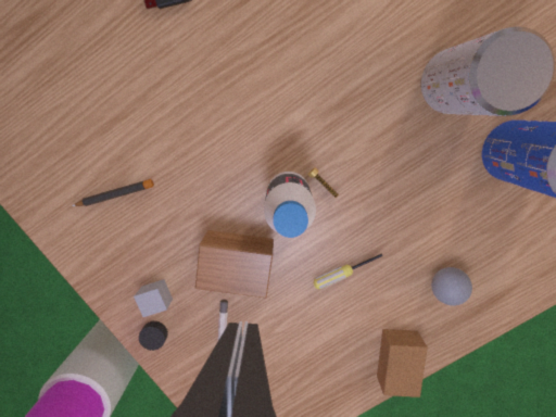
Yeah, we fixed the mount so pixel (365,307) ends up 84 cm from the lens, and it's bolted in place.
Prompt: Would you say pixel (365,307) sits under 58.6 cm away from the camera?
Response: No.

